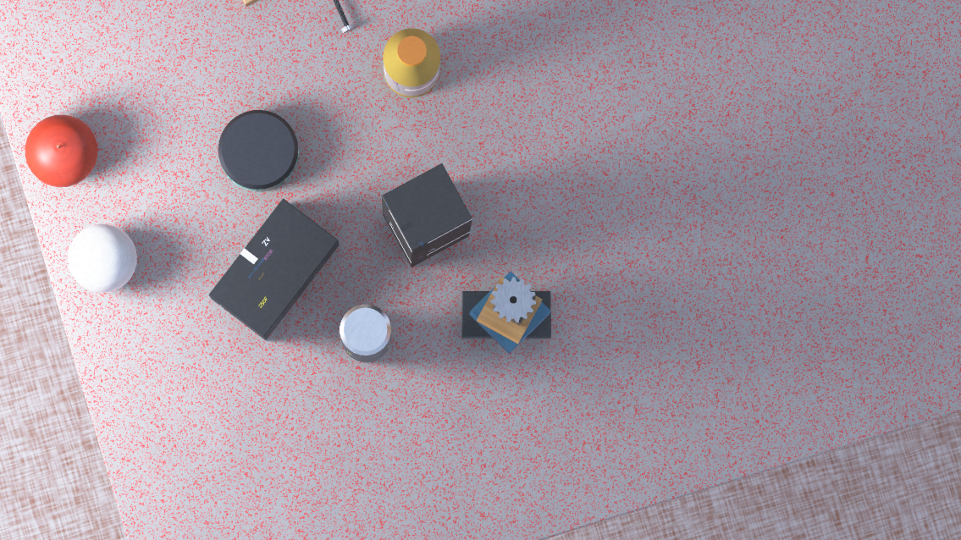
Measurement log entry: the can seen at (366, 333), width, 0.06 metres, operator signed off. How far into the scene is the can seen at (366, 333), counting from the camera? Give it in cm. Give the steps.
Real span ≈ 6.0 cm (given)
Opposite edges: (339, 333), (390, 333)
Apparent span = 390 − 339 = 51 px
Focal length ≈ 4040 px
Depth = focal length × real span ÷ apparent span = 4040 × 6.0 ÷ 51 = 475.3 cm
